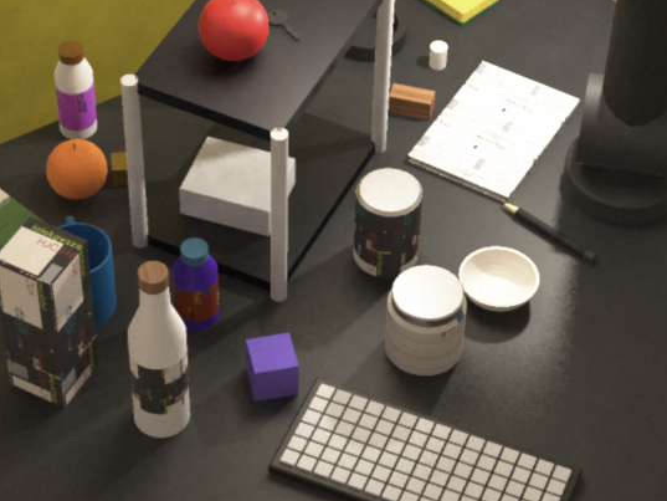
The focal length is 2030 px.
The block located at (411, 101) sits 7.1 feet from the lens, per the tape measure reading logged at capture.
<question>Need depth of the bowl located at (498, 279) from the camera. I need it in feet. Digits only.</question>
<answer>6.6</answer>
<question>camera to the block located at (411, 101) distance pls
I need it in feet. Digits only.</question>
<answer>7.1</answer>
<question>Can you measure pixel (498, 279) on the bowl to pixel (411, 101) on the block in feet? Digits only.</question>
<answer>0.8</answer>
